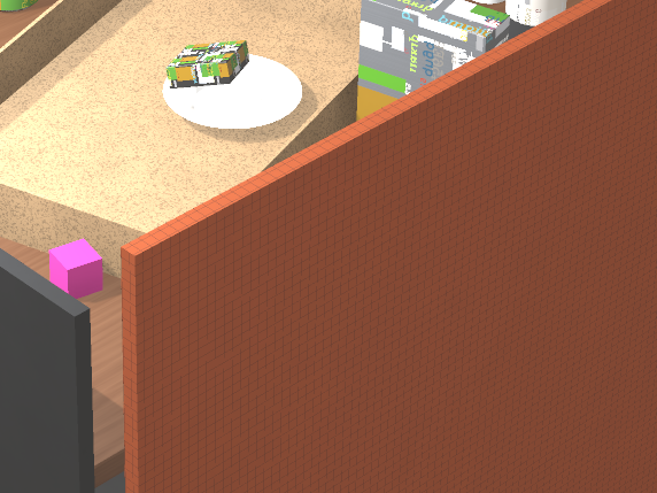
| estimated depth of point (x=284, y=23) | 3.6 metres |
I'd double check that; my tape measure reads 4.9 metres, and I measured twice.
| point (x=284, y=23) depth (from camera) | 4.9 metres |
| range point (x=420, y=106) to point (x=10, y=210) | 0.8 metres |
